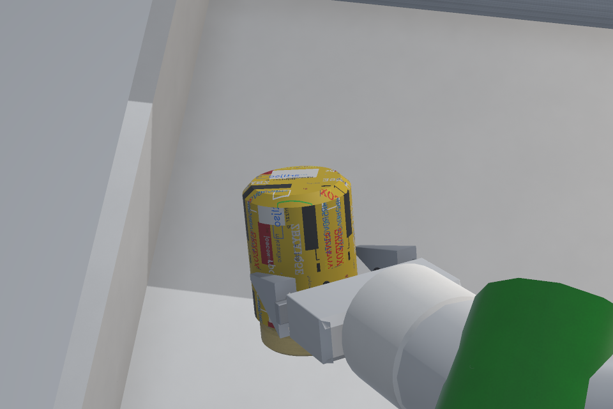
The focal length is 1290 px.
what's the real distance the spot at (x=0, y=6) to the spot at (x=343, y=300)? roughly 1823 mm
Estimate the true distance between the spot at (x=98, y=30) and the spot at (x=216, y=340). roughly 1407 mm
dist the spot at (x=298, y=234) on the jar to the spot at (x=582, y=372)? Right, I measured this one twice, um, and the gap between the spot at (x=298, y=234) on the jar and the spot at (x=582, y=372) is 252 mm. 252 mm
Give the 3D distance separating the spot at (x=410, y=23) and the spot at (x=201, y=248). roughly 299 mm
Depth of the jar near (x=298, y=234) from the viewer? roughly 788 mm
